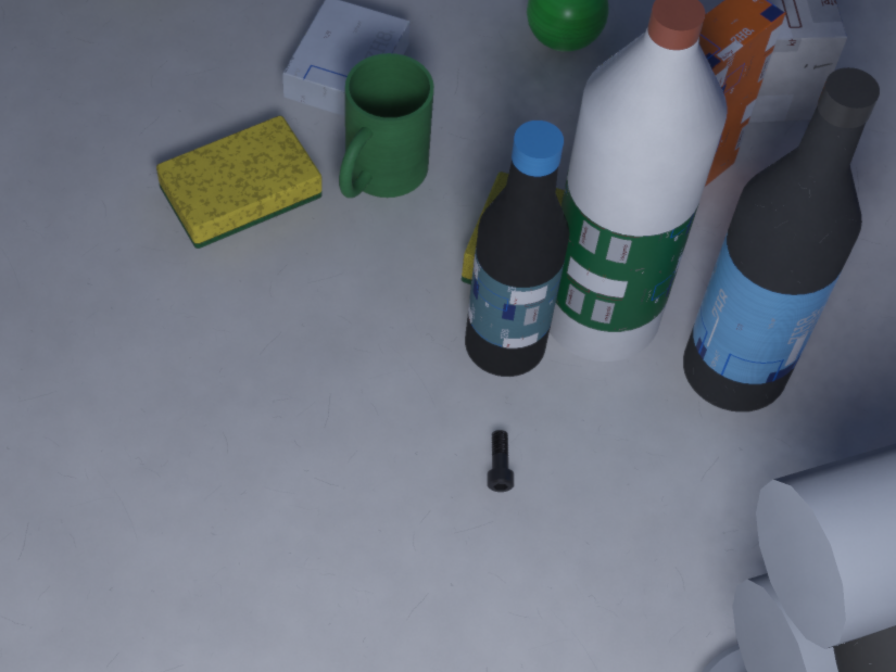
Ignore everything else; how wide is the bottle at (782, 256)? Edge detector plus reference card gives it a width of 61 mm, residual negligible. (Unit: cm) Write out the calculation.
Physical size ~ 6.1 cm, as given
Answer: 6.1 cm
